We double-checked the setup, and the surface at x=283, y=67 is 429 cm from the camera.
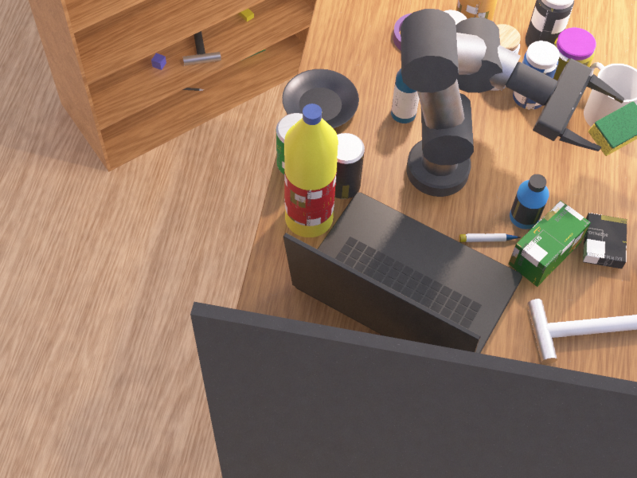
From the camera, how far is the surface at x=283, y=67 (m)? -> 4.29
